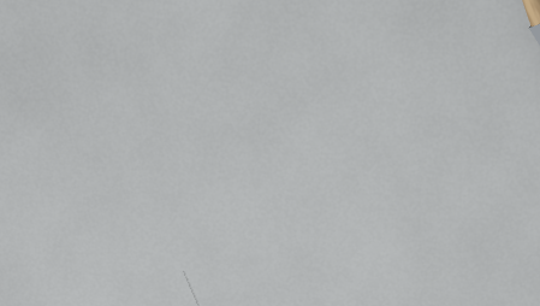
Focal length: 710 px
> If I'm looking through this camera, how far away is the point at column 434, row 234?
145mm
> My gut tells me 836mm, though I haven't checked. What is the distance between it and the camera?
145mm
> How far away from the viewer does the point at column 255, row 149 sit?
147mm
